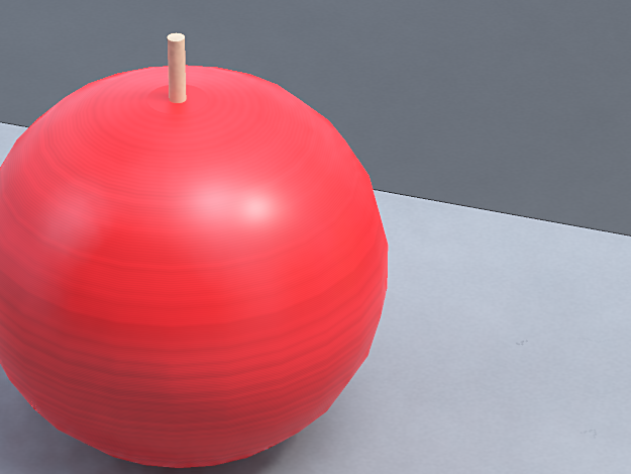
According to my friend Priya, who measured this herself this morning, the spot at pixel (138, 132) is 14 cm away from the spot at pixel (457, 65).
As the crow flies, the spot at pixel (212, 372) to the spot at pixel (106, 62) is 14.6 cm.
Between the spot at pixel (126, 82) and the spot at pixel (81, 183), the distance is 2.3 cm.
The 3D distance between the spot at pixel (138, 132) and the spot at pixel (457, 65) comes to 14 cm.
